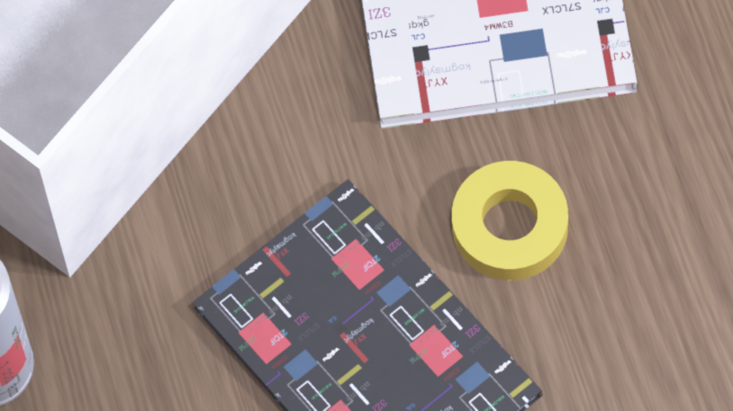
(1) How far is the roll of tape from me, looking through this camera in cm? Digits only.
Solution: 264
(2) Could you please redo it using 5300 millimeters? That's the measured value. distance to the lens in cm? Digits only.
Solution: 530
